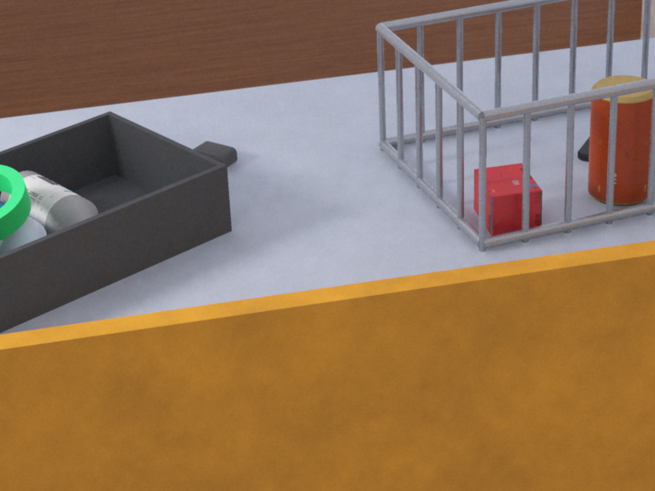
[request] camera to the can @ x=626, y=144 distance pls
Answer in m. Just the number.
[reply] 1.73
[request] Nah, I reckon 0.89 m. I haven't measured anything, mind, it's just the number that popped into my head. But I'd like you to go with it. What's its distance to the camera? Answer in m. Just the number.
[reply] 1.73
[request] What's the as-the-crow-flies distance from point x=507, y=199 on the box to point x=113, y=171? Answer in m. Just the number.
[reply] 0.45
